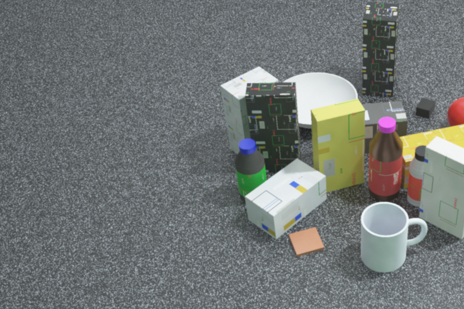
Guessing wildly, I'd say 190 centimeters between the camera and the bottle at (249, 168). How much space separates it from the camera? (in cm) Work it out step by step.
True size: about 5.4 cm
Edges: (236, 172), (265, 167)
Size in the image = sqrt((265 - 236)^2 + (172 - 167)^2) = 29 px
Focal length: about 690 px
Distance from the camera = focal length * true size / size in the image = 690 * 5.4 / 29 = 128.5 cm
